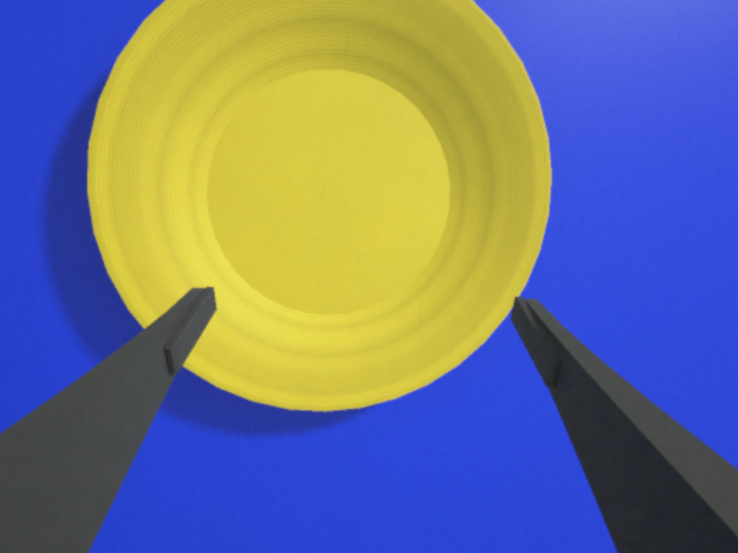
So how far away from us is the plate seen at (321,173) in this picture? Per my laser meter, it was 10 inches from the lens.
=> 10 inches
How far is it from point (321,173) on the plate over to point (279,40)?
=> 2.9 inches
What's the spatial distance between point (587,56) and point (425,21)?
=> 4.4 inches
